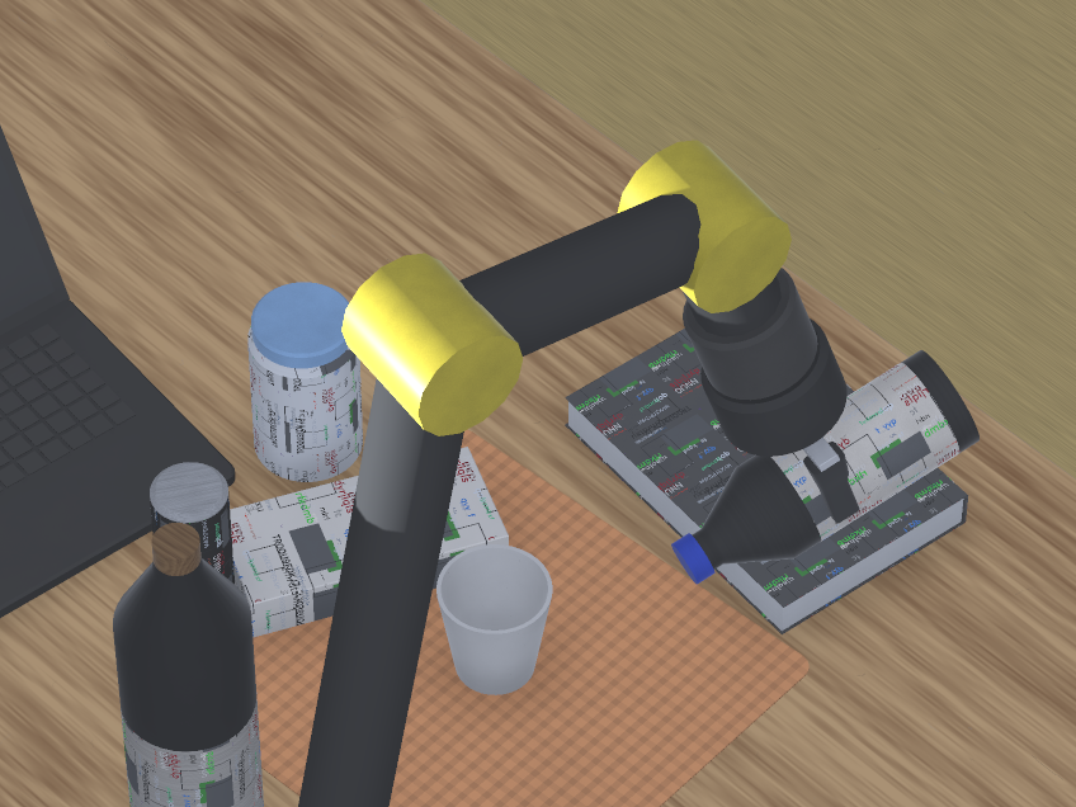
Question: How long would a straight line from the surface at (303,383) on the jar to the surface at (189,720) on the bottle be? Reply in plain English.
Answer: In the real scene, the surface at (303,383) on the jar and the surface at (189,720) on the bottle are separated by 0.37 m, point to point.

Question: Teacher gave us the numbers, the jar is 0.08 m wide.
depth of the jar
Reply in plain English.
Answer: The range from the camera to the jar is 3.73 m.

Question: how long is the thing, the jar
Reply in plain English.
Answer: The true length of the jar, not its pixel size, is 0.15 m.

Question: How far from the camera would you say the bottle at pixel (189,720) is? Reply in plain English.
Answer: The depth of the bottle at pixel (189,720) is 3.42 m.

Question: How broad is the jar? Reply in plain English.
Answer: The jar has a width of 0.08 m.

